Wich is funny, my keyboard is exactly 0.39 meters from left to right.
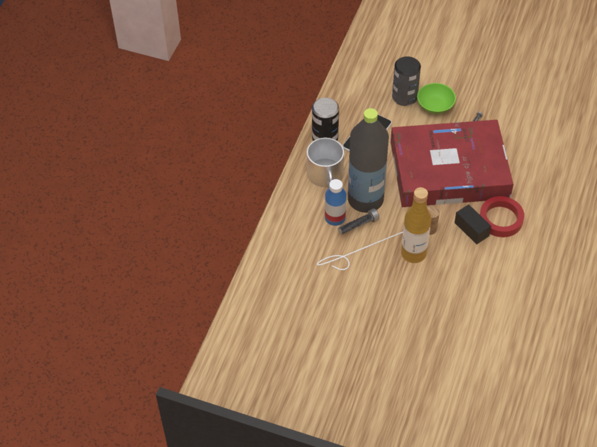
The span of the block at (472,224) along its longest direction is 0.09 meters.
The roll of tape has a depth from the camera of 2.86 meters.
